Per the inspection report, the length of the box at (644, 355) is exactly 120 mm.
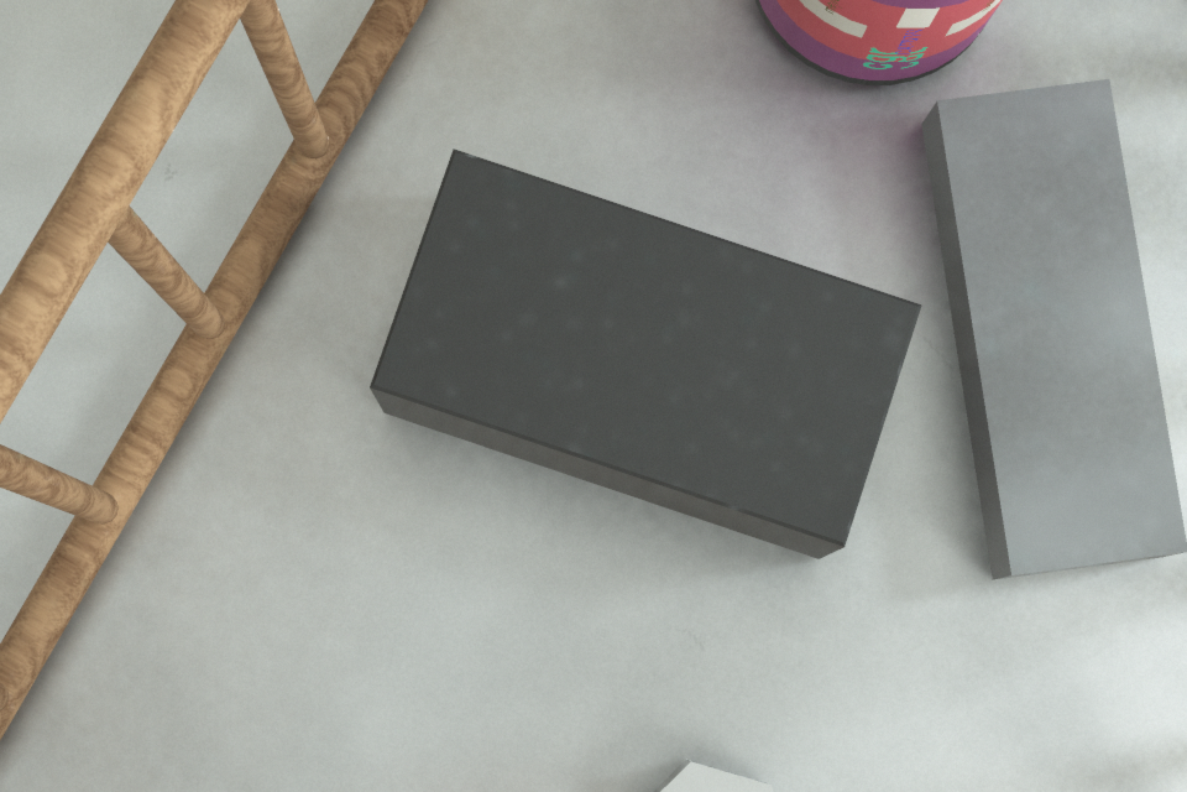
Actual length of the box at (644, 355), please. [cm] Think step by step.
Real size ≈ 12.0 cm (your figure)
So the length is 12.0 cm.
